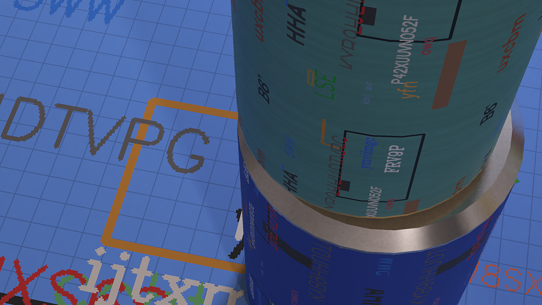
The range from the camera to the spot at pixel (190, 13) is 39.2 cm.
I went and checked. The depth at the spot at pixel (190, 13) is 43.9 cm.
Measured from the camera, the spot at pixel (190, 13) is 43.9 cm away.
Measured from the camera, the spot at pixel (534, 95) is 41.5 cm away.
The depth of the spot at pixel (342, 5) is 17.1 cm.
